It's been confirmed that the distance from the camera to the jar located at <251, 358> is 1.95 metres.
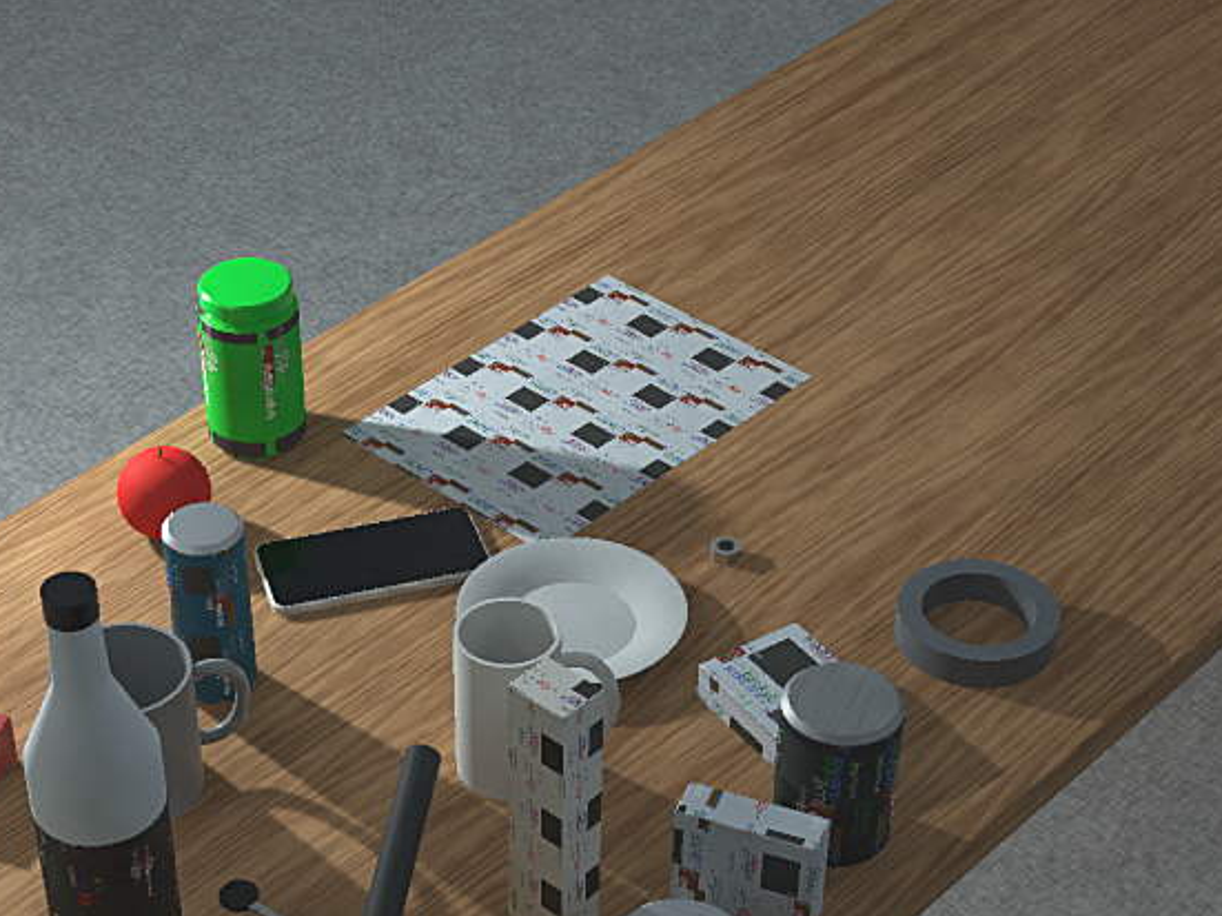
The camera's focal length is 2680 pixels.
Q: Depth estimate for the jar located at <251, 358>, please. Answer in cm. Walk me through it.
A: Distance = 195.0 cm (given)
Answer: 195.0 cm
